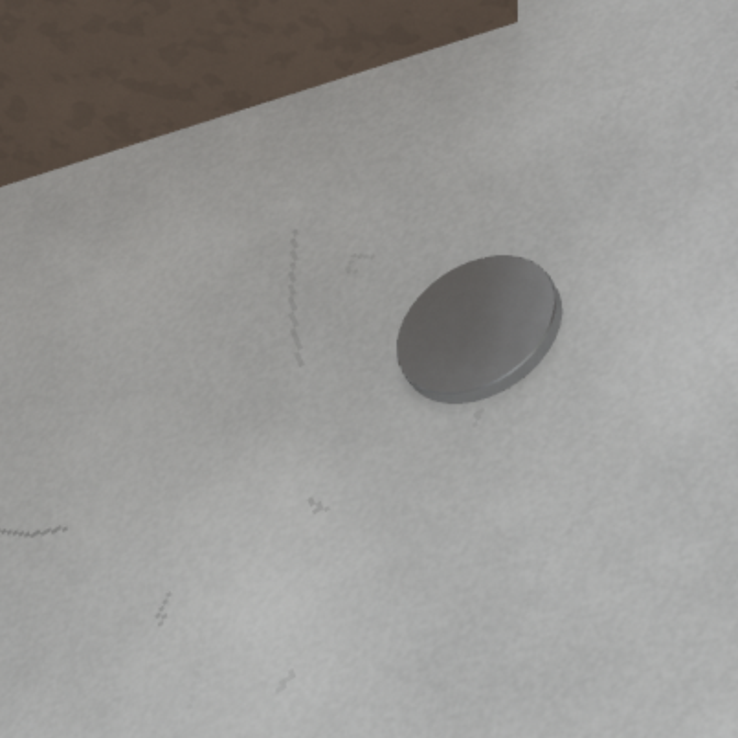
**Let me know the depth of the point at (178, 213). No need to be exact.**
About 33 cm

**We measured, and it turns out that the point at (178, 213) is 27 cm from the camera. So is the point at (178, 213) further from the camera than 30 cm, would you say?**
Nope

